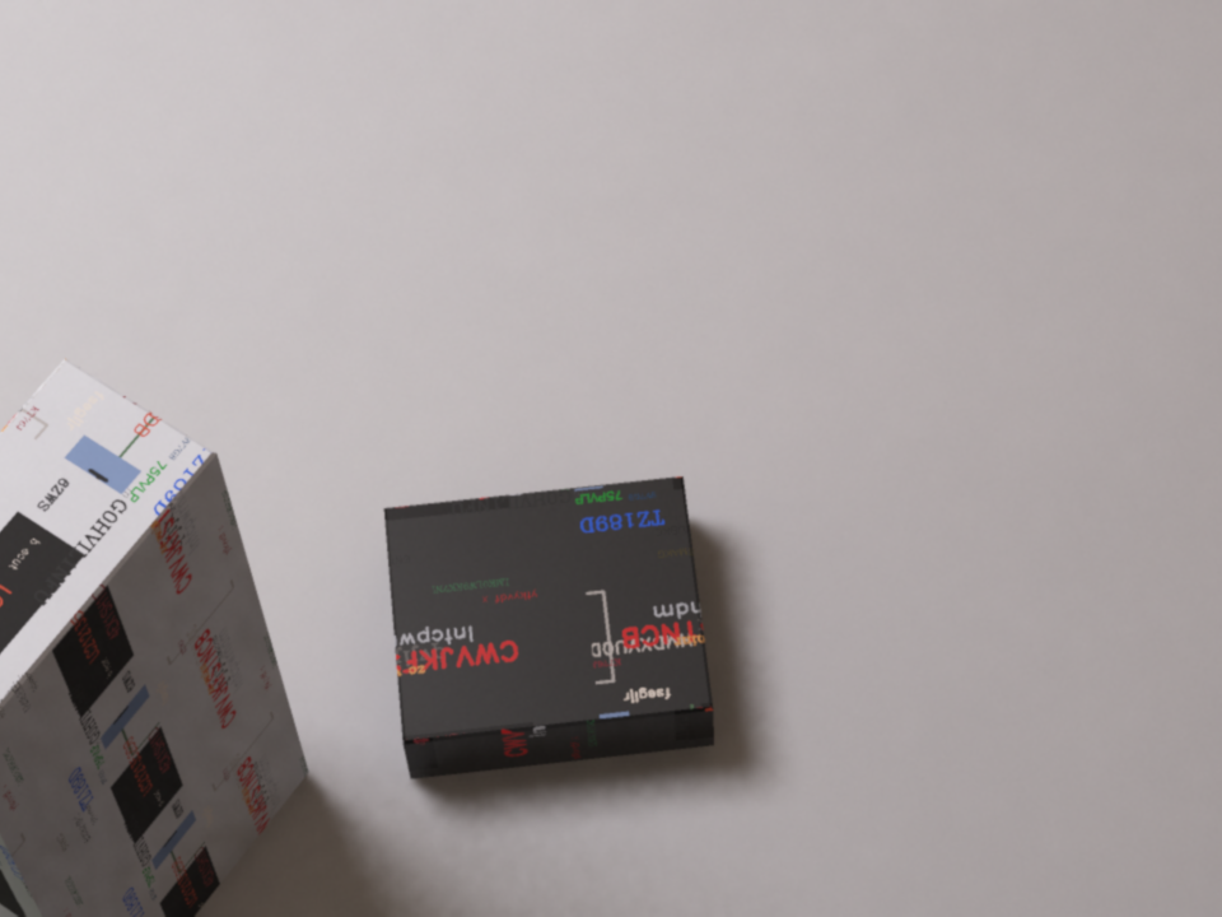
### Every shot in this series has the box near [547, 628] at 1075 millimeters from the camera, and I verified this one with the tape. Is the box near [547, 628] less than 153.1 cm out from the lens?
yes

